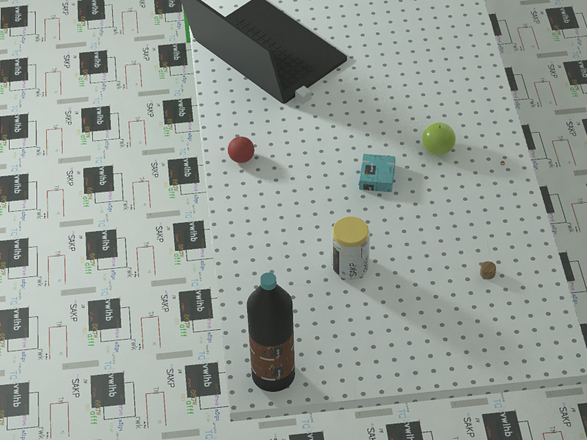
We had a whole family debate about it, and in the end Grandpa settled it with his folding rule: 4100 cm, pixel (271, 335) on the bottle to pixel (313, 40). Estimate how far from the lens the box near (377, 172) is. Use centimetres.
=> approximately 343 cm
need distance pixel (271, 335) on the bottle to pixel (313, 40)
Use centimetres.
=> It looks closer to 103 cm, so I'd double-check that 4100 cm.
